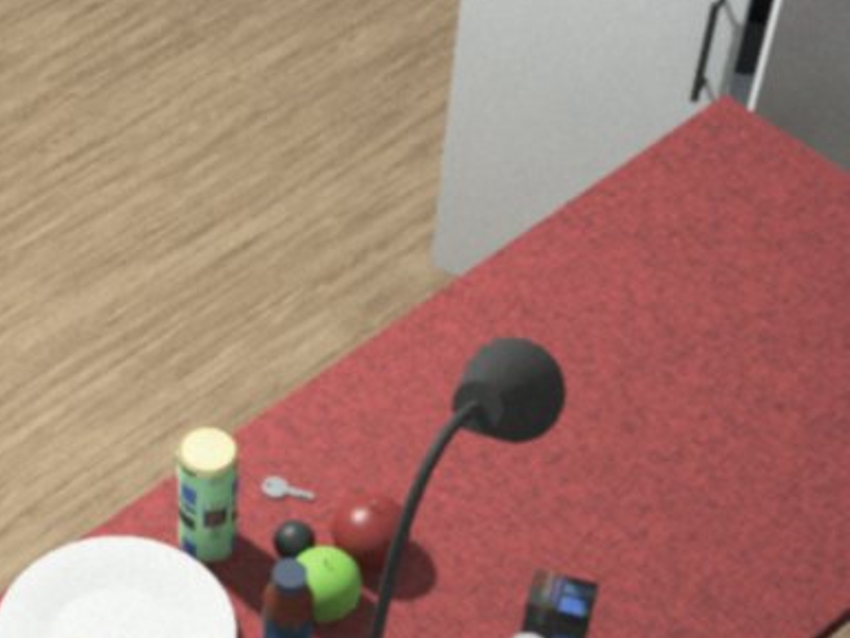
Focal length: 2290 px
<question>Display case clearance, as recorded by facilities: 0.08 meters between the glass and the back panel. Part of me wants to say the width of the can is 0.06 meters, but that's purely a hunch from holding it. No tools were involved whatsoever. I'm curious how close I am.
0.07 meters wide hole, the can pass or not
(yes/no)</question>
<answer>Yes</answer>
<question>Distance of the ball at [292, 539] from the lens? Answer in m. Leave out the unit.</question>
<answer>2.06</answer>
